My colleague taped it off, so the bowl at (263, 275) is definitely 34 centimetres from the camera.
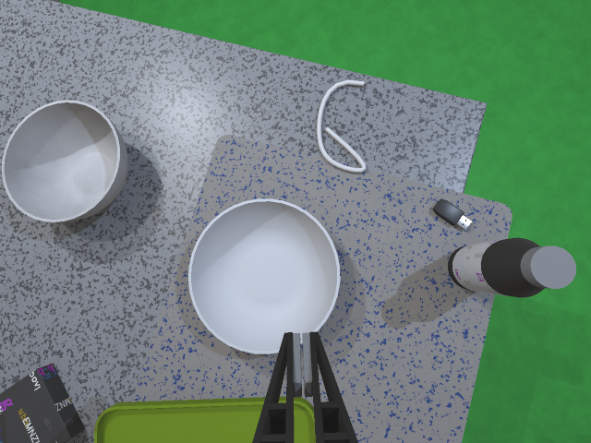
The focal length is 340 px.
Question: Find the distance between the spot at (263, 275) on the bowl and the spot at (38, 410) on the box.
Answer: 24.7 centimetres

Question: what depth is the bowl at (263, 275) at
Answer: 34 centimetres

